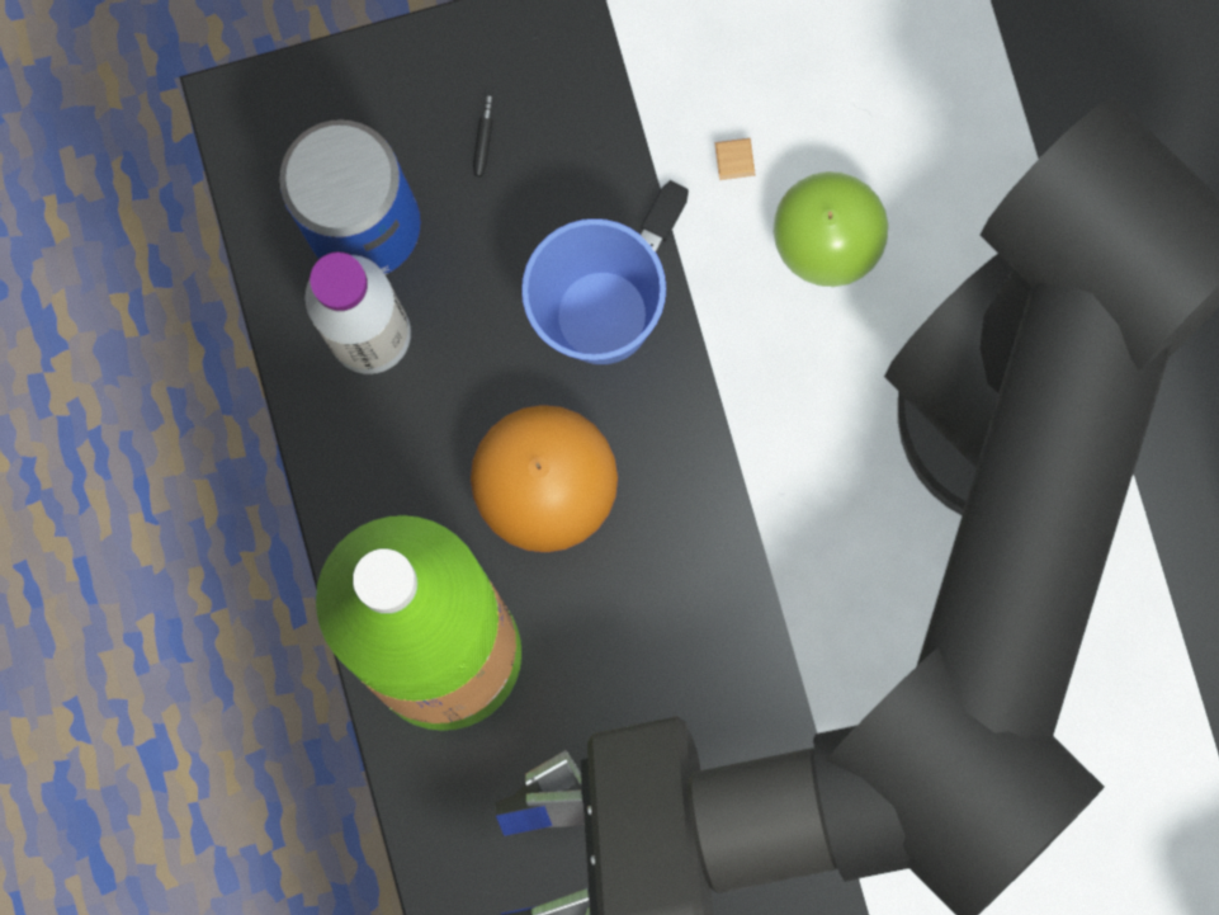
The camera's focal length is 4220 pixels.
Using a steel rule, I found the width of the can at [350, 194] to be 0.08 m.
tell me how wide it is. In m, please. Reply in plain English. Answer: According to the information above, 0.08 m.
